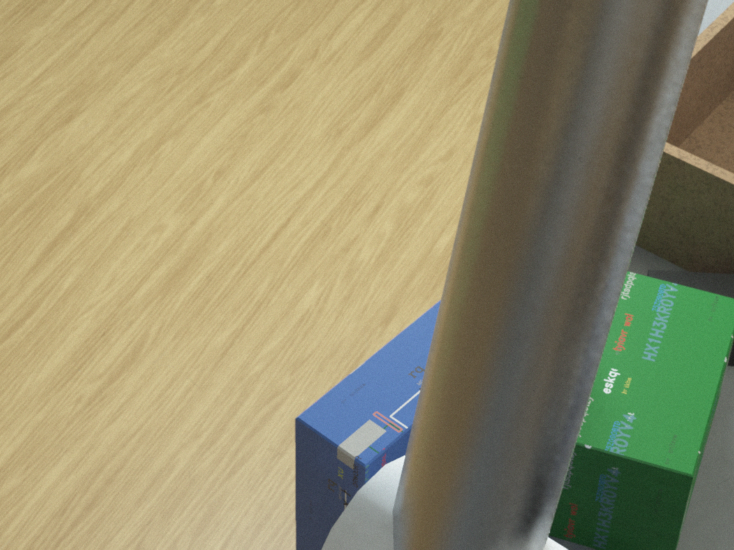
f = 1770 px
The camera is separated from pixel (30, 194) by 2065 millimeters.
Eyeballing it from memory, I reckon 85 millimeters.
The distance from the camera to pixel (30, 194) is 2065 millimeters.
